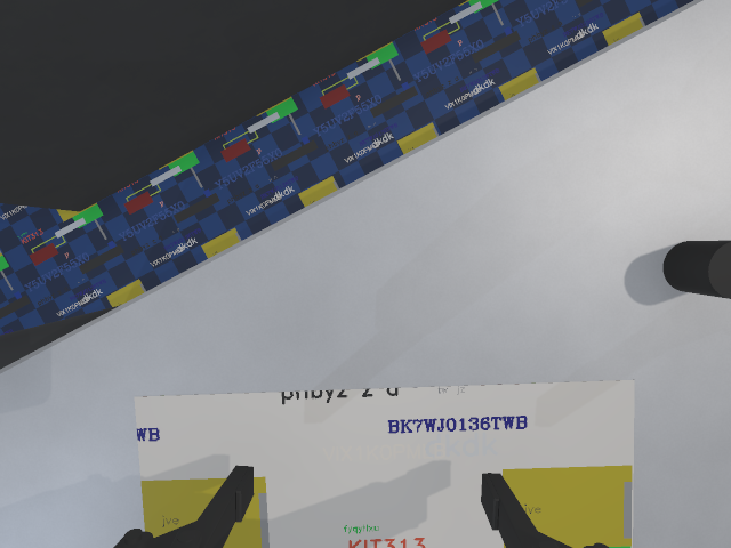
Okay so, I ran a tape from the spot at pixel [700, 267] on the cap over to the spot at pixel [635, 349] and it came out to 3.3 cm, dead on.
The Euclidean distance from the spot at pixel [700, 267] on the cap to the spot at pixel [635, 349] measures 3.3 cm.
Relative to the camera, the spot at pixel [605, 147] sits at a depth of 13.3 cm.
